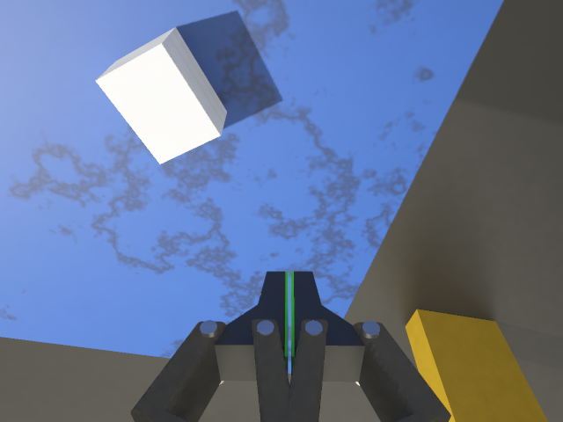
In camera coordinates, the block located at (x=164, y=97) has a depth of 28cm.
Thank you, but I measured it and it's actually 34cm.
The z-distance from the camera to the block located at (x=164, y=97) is 34cm.
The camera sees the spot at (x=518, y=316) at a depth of 213cm.
